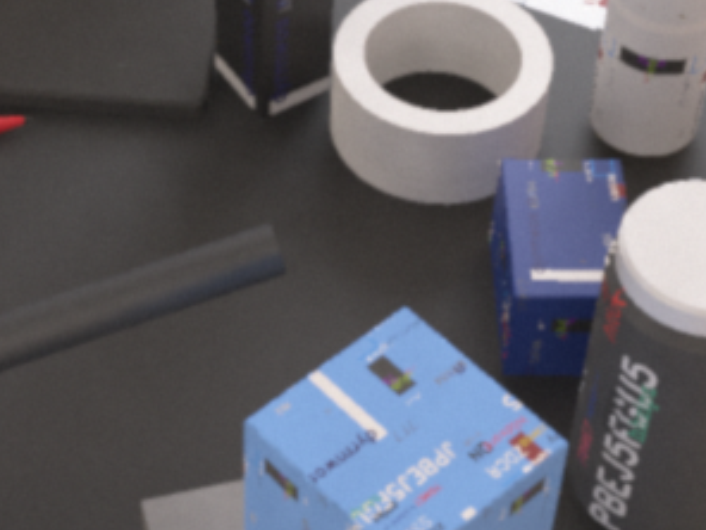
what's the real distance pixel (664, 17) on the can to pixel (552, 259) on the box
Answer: Estimated: 0.13 meters.
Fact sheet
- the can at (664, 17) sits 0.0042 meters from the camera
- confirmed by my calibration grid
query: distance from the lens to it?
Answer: It looks closer to 0.946 meters, so I'd double-check that 0.0042 meters.
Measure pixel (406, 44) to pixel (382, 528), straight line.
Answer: Around 0.452 meters, point to point.
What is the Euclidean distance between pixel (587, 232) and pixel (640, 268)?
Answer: Straight line: 0.14 meters.
